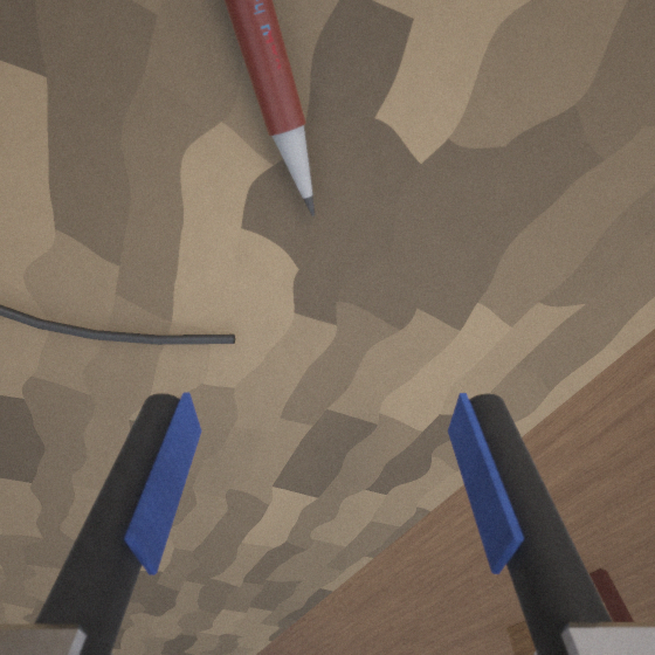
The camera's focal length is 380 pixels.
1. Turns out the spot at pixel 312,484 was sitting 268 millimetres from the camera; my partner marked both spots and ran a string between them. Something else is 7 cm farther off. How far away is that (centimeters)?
It works out to 33.8 cm.
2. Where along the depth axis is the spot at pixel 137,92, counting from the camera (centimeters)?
The depth is 12.8 cm.
